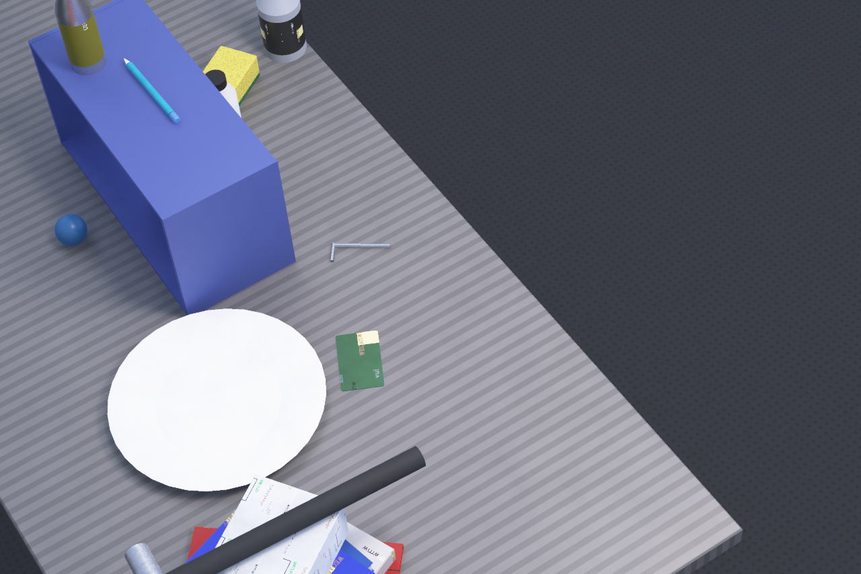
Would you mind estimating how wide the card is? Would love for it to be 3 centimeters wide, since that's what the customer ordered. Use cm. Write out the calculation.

Depth ≈ 225.0 cm
Opposite edges: (338, 363), (381, 358)
Span in pixels = √((381 − 338)² + (363 − 358)²) = 43 px
Focal length ≈ 1800 px
True span = depth × span in pixels / focal length = 225.0 × 43 / 1800 = 5.4 cm
